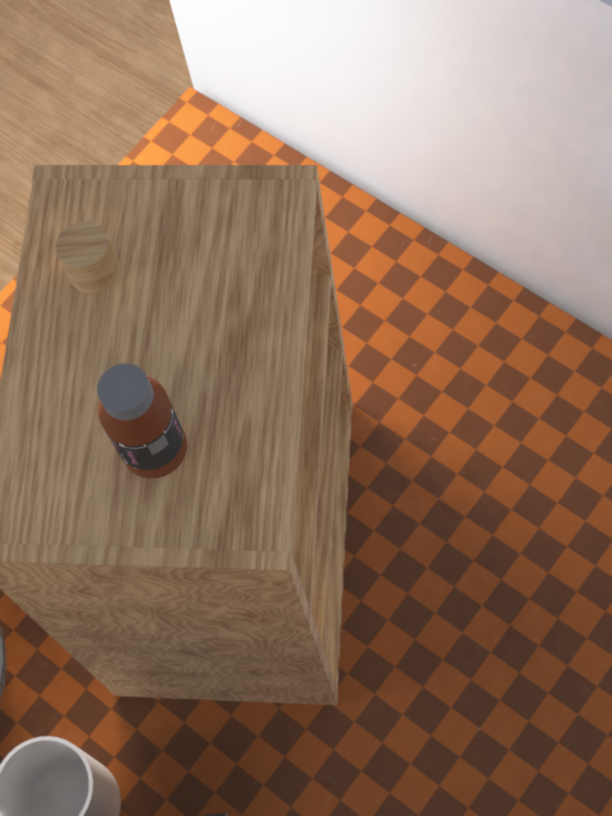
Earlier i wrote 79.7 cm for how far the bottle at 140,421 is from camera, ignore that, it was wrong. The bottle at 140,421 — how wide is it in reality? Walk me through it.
Distance from the camera ≈ 79.6 cm
Endpoints: (108, 436), (171, 404)
Size in the image = √((171 - 108)² + (436 - 404)²) = 71 px
Focal length ≈ 1360 px
True size = distance from the camera × size in the image / focal length = 79.6 × 71 / 1360 = 4.2 cm
